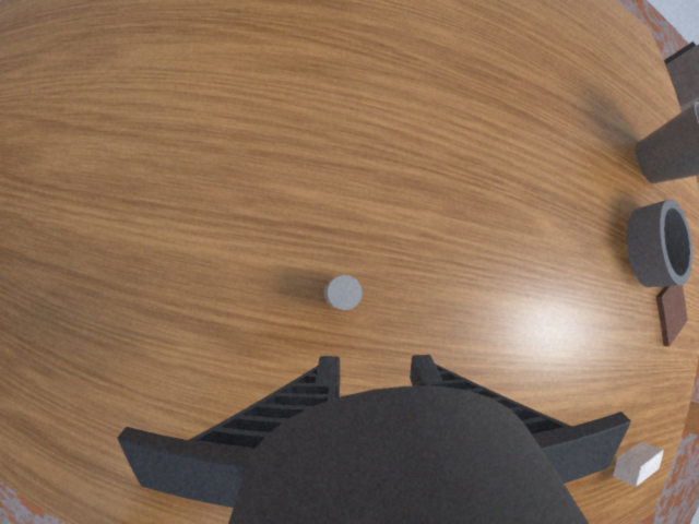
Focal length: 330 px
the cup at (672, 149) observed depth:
0.233 m
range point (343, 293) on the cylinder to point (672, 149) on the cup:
0.404 m
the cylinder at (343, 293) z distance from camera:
0.194 m
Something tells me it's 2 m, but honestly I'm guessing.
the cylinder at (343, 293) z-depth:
0.194 m
